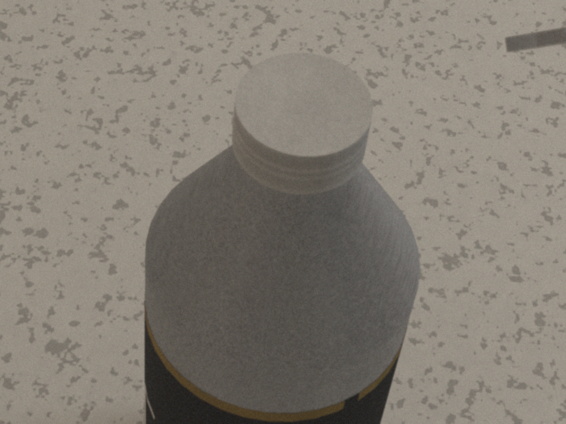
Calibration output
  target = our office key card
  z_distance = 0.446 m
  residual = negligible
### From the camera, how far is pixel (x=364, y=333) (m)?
0.329

